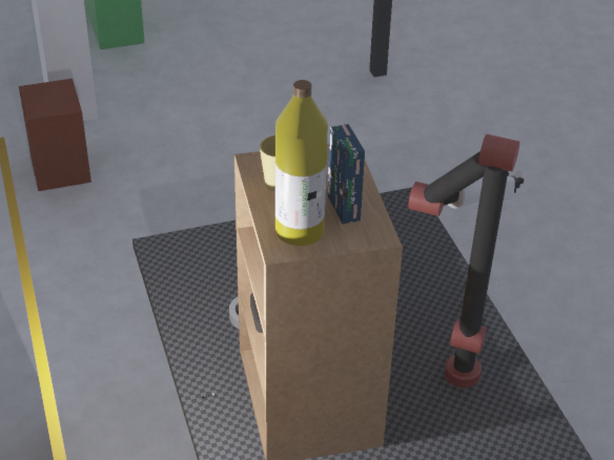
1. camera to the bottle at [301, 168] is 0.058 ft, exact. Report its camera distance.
It looks closer to 6.2 ft, so I'd double-check that 0.058 ft.
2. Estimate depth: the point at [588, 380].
around 11 ft
